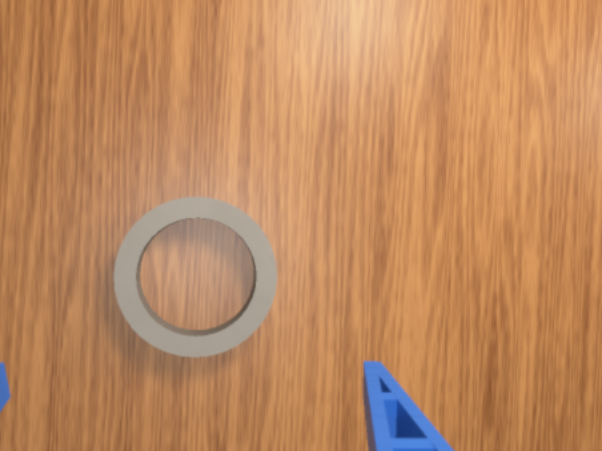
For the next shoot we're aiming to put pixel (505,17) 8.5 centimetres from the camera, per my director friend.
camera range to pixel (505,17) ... 46.6 centimetres
